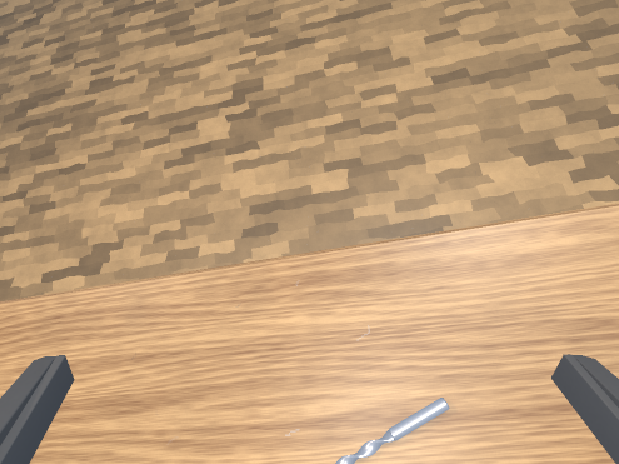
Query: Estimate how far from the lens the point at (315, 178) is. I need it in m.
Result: 1.06
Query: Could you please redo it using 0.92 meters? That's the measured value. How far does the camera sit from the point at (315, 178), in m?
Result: 0.92
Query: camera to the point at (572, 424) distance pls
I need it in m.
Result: 0.144
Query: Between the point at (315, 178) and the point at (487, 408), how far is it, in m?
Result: 0.798
